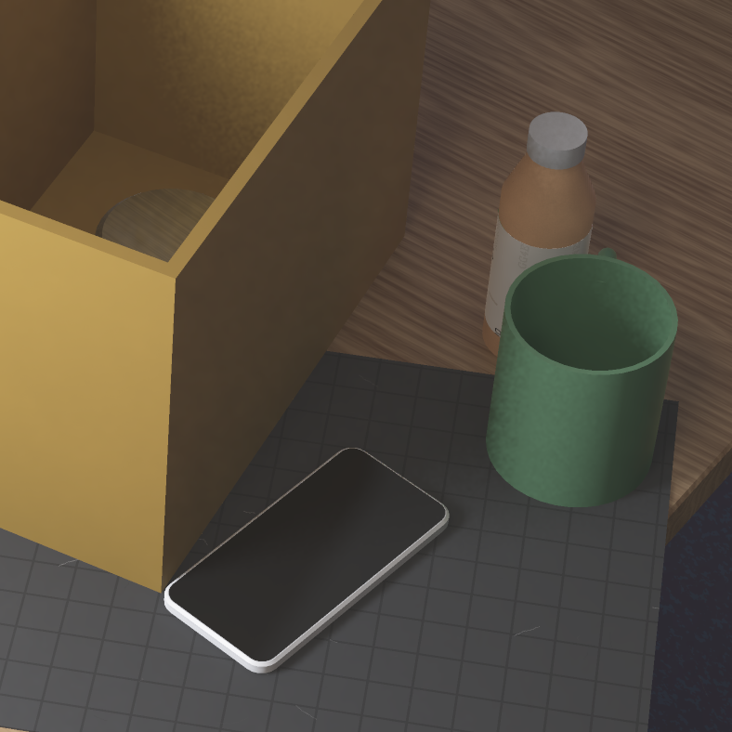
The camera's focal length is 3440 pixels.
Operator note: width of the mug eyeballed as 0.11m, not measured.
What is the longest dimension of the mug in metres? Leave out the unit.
0.13

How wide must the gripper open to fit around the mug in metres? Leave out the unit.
0.09

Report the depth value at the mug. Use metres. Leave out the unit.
1.73

